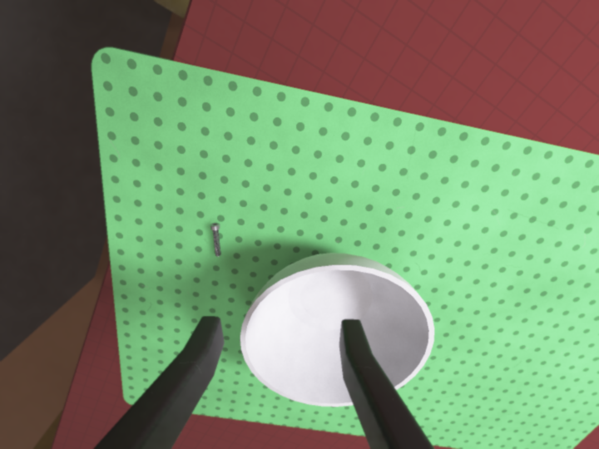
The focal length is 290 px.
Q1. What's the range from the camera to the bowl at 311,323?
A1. ~8.7 inches

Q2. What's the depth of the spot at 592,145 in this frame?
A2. ~6.6 inches

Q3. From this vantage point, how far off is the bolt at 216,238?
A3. ~7.5 inches

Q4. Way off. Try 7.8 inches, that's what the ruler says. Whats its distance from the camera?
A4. 7.8 inches

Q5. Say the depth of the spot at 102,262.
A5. ~48.6 inches

